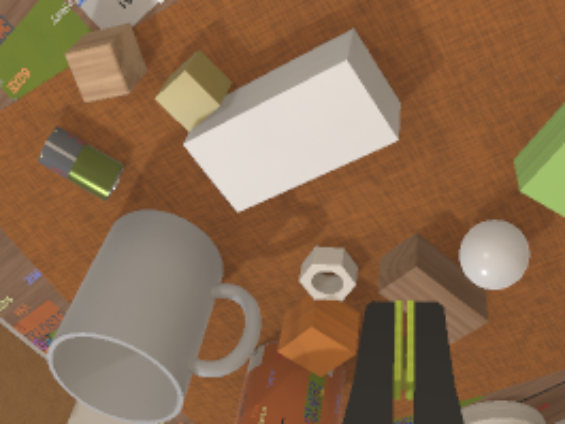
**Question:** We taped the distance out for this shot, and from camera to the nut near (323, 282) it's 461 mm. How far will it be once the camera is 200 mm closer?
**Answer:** 261 mm.

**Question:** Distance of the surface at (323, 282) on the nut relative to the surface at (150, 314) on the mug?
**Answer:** 126 mm.

